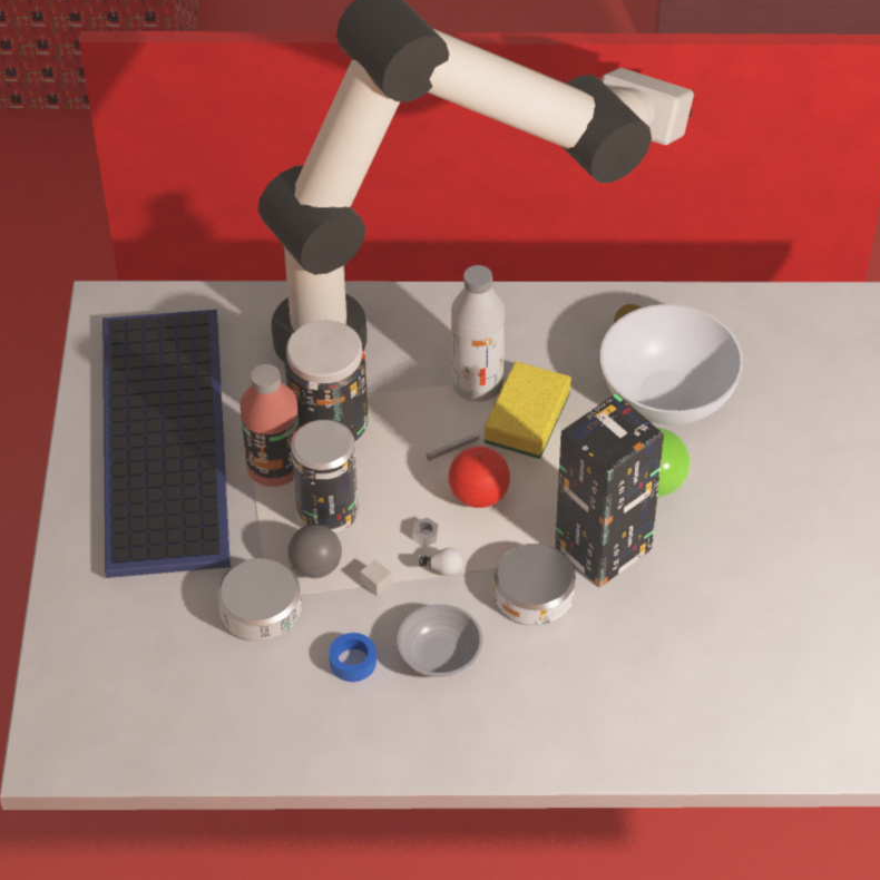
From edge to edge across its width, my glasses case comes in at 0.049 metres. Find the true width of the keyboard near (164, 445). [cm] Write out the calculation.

Distance from the camera ≈ 257.7 cm
Edge pixels: (104, 446), (223, 440)
Span in the image = √((223 − 104)² + (446 − 440)²) = 119 px
Focal length ≈ 2360 px
Physical span = distance from the camera × span in the image / focal length = 257.7 × 119 / 2360 = 13.0 cm
